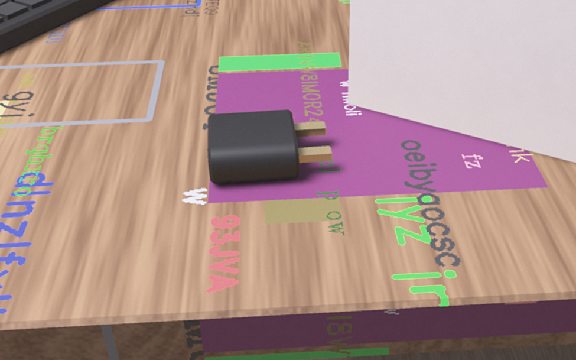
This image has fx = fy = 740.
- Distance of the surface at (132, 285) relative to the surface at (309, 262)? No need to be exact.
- 0.07 meters
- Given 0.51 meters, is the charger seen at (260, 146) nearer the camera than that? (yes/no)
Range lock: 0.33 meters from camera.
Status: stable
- yes
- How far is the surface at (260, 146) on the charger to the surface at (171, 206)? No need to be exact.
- 0.05 meters
